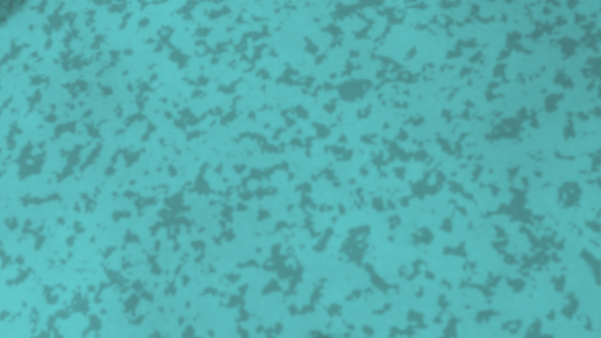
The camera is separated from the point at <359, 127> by 0.175 m.
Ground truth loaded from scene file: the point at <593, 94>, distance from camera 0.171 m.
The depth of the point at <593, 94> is 0.171 m.
